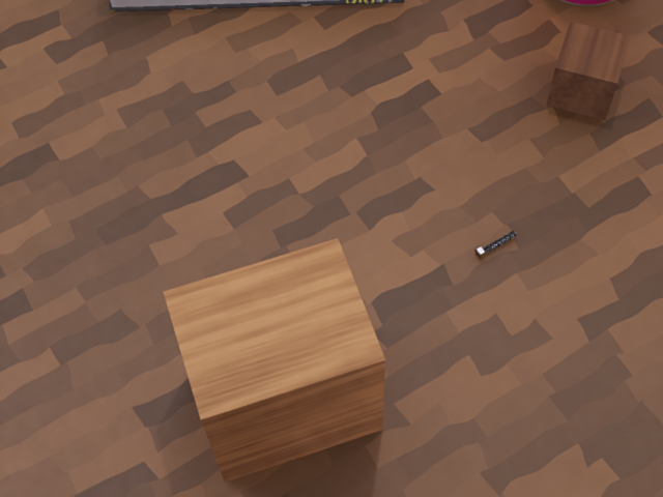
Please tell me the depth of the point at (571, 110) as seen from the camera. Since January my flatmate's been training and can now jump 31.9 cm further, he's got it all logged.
~49.4 cm
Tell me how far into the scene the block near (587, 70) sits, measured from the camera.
~47.2 cm
